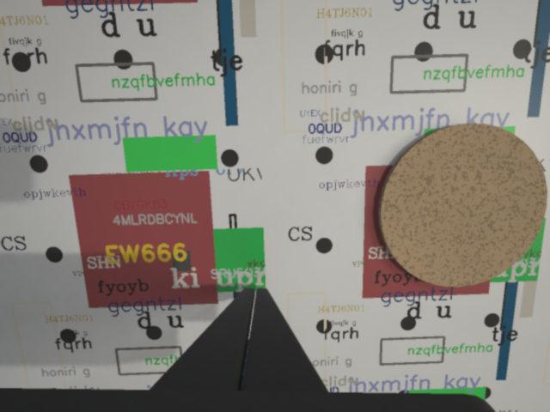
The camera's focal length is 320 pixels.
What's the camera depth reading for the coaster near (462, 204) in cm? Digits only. 16.6
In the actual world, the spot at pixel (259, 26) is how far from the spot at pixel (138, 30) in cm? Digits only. 5.8
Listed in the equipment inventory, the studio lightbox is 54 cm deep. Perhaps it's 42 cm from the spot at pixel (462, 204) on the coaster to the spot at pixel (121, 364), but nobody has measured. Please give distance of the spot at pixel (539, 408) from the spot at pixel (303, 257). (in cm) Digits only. 17.8
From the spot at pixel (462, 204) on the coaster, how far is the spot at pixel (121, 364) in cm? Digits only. 21.1
